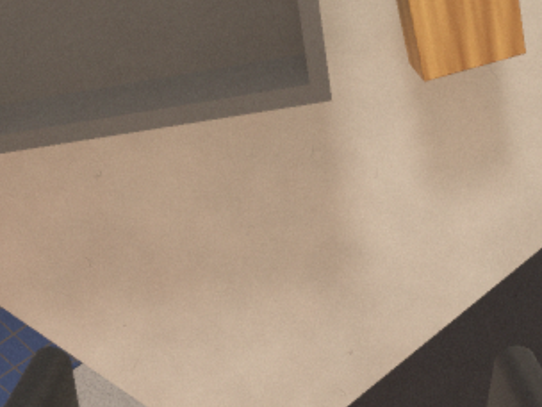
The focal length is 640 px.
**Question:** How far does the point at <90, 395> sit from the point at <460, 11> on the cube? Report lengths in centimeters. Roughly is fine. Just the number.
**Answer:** 122

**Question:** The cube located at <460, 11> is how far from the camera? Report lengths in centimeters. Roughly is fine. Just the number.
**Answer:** 20

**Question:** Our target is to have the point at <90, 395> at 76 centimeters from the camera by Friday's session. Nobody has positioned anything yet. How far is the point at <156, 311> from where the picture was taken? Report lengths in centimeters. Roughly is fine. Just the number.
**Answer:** 29

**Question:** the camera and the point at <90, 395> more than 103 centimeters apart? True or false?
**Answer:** True.

